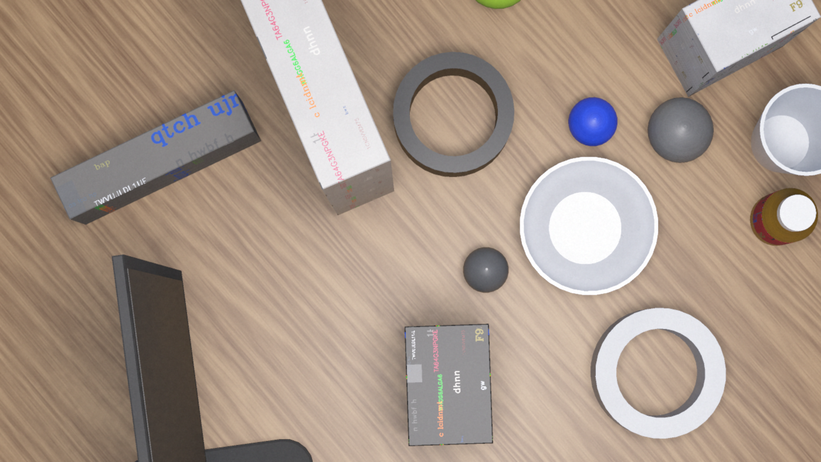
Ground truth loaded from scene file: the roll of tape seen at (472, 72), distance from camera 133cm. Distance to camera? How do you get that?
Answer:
Distance ≈ 133.0 cm (from the question)
No estimate is needed, so the answer is 133.0 cm.
